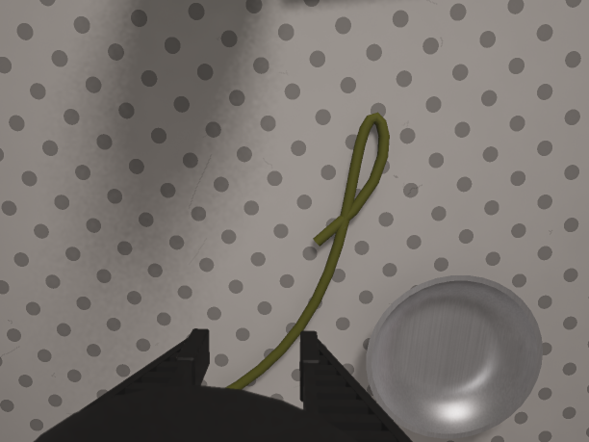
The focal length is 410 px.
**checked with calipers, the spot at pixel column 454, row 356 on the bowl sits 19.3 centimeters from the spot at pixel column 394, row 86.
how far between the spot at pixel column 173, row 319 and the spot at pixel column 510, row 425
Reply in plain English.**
From the spot at pixel column 173, row 319 to the spot at pixel column 510, row 425 it is 26.3 centimeters.

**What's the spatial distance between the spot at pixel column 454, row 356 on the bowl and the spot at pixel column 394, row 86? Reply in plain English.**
A string stretched from the spot at pixel column 454, row 356 on the bowl to the spot at pixel column 394, row 86 would measure 19.3 centimeters.

